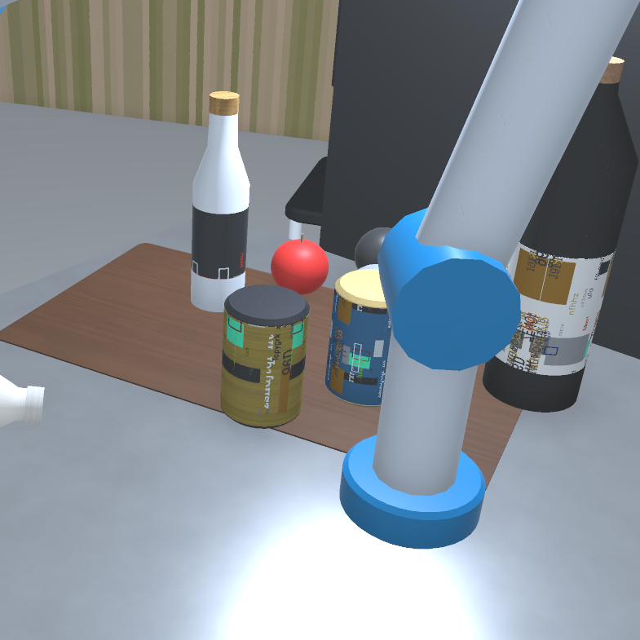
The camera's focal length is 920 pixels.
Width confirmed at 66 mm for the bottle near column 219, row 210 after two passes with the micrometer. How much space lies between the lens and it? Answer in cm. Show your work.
Physical span = 6.6 cm (from the question)
Edges: (192, 201), (248, 202)
Span in the image = √((248 - 192)² + (202 - 201)²) = 56 px
Distance from the camera = focal length × physical span / span in the image = 920 × 6.6 / 56 = 108.4 cm
